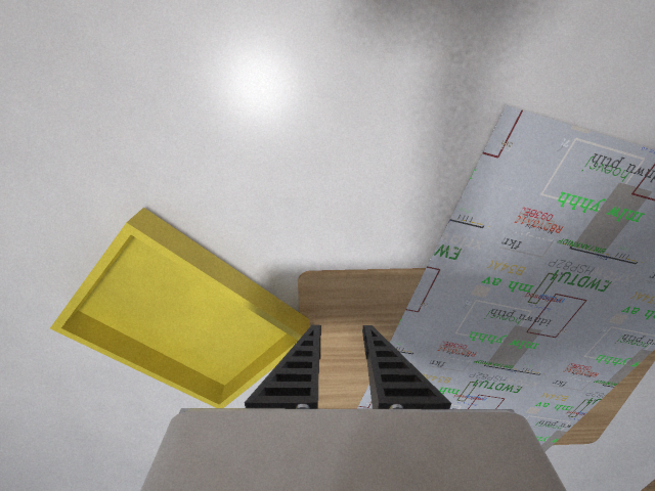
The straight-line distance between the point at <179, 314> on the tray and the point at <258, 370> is 3 inches.
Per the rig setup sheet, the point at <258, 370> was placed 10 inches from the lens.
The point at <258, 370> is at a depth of 10 inches.
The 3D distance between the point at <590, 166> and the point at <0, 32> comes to 13 inches.
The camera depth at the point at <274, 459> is 4 inches.
